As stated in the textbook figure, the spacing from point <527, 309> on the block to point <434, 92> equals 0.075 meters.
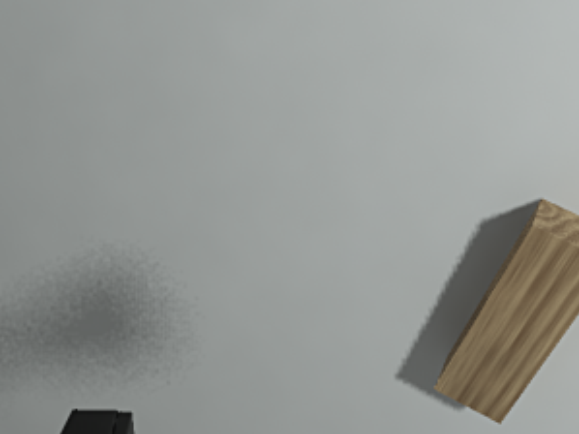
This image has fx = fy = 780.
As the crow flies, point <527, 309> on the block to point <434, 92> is 0.075 meters.
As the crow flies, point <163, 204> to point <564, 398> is 0.17 meters.
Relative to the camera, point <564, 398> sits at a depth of 0.281 meters.
